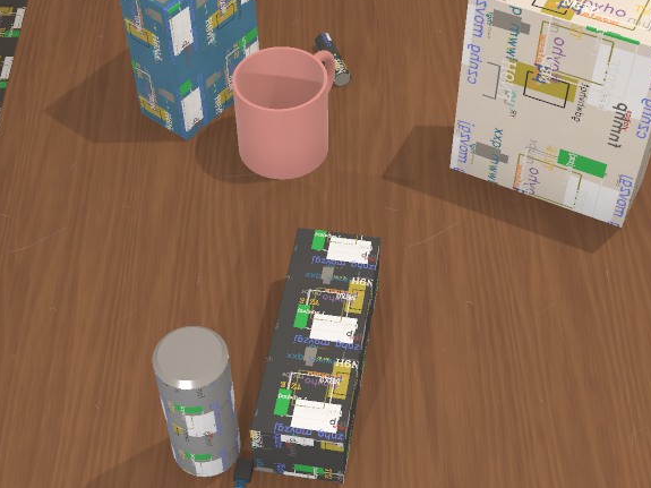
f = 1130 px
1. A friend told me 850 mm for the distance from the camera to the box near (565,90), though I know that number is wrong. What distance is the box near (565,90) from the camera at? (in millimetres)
942
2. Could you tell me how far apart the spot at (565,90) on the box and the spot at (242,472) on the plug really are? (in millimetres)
411
